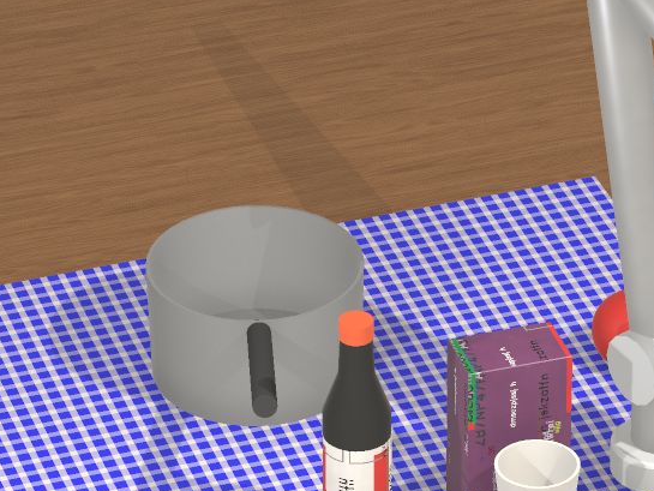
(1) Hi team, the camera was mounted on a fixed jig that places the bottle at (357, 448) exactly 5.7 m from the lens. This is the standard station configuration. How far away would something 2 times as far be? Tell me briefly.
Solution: It works out to 11.4 m.
